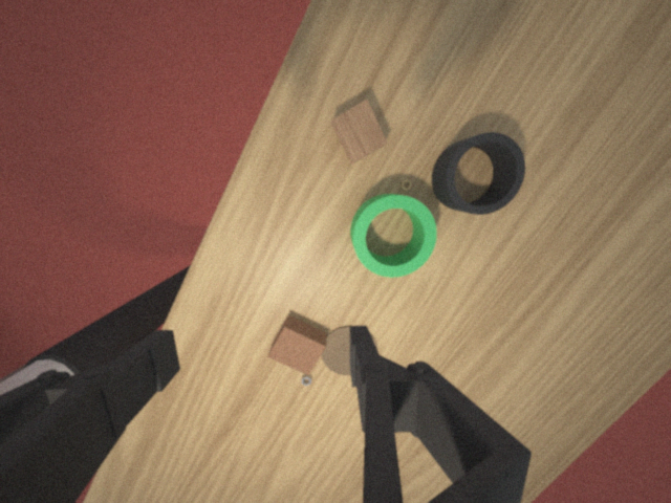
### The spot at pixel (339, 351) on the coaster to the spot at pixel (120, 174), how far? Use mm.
1372mm

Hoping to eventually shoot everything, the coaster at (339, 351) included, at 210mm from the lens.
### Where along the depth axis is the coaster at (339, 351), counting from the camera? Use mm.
424mm

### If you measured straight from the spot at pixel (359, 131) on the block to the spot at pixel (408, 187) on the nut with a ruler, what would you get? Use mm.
102mm

